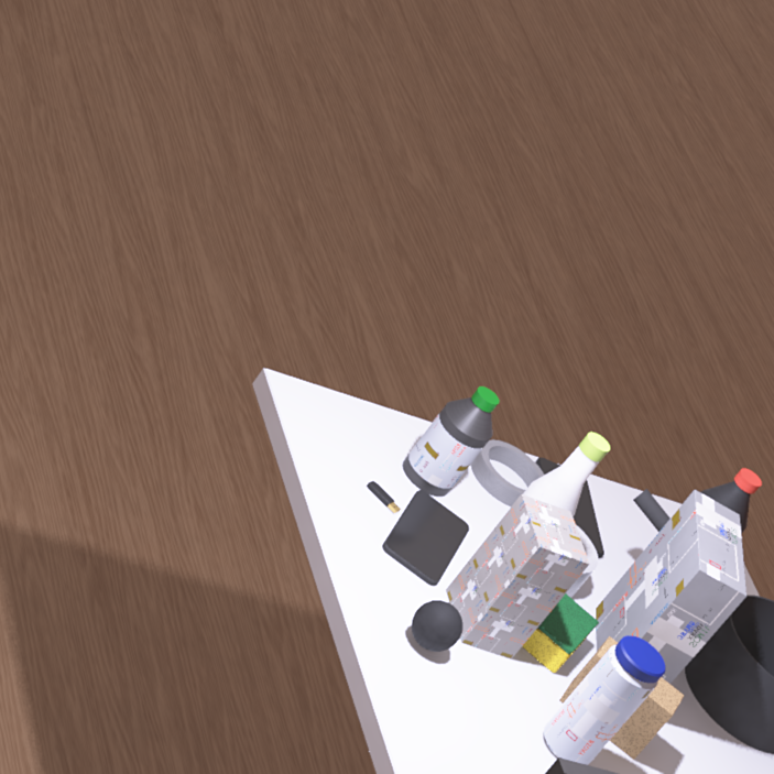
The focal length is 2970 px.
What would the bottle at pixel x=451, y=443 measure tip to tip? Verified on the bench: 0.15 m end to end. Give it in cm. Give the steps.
Real span = 15.0 cm (from the question)
Answer: 15.0 cm
